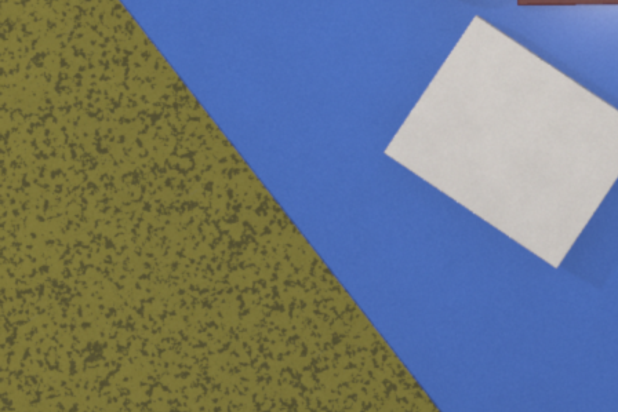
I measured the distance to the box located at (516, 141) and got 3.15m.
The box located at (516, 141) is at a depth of 3.15m.
